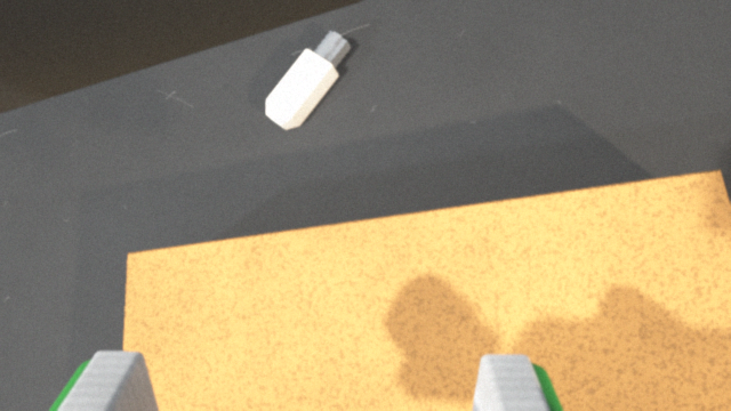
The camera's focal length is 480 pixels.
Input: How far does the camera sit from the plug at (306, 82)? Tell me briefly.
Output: The plug at (306, 82) sits about 0.238 m away.
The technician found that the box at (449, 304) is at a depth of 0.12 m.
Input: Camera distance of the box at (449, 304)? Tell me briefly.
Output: 0.12 m, going by the figure you gave.
